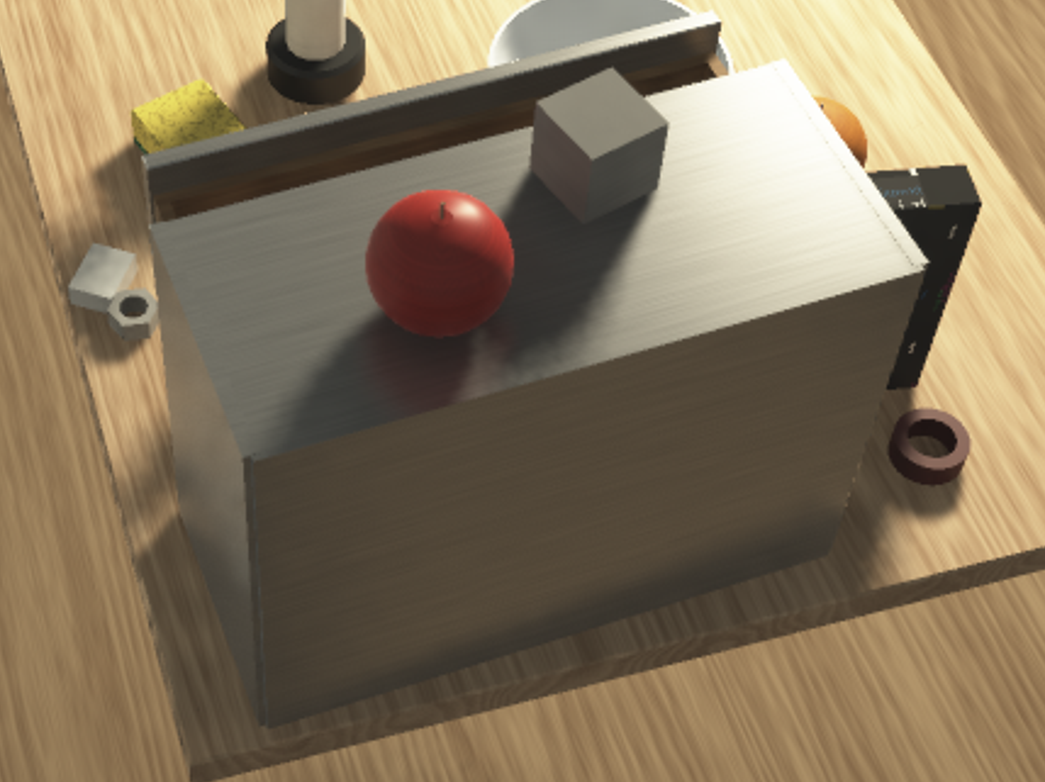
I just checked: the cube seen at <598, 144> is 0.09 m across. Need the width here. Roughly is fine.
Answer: 0.09 m wide.
